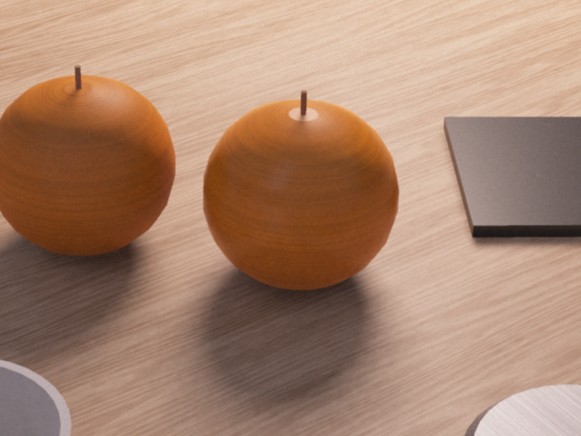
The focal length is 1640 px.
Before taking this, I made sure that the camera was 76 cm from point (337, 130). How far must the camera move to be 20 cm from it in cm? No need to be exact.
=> 56
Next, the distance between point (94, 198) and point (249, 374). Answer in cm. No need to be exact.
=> 11
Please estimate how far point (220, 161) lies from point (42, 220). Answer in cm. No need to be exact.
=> 9
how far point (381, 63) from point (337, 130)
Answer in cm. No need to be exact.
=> 26
